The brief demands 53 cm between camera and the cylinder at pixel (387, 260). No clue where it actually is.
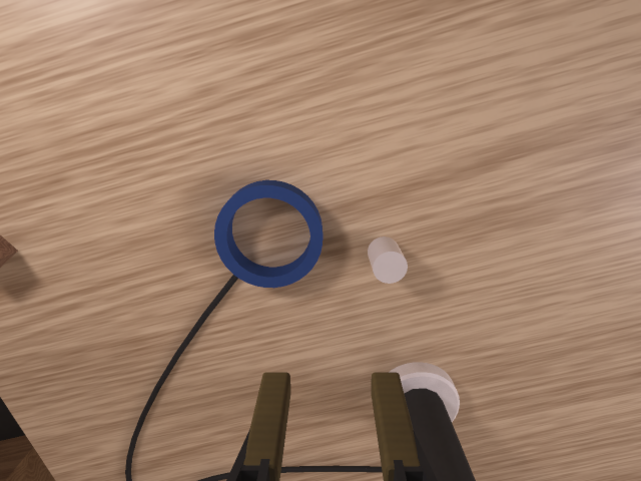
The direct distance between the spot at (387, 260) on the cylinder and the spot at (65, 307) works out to 33 cm.
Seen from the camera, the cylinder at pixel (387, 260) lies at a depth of 35 cm.
